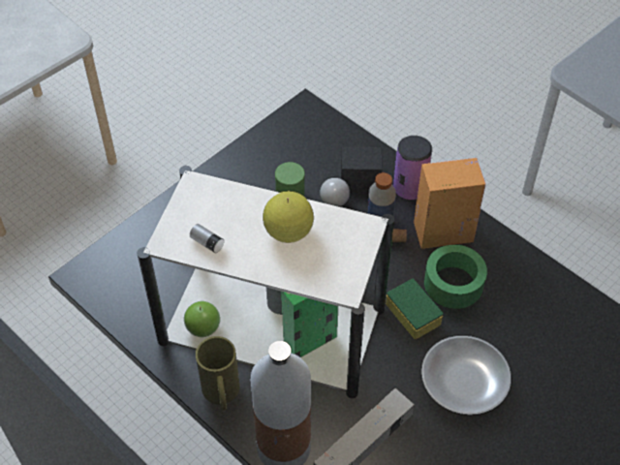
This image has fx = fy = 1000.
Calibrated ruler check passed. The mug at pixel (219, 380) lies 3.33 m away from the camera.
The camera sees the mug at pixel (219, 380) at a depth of 3.33 m.
